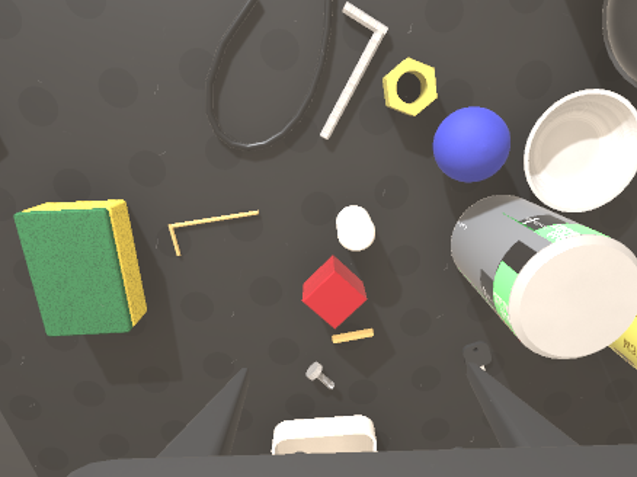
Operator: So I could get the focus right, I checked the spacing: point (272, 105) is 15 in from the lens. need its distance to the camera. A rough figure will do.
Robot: 15 in
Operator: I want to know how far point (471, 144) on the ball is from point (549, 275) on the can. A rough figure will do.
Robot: 5 in
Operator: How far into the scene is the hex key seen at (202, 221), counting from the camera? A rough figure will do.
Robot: 16 in
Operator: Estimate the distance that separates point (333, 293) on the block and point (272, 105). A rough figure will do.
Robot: 7 in
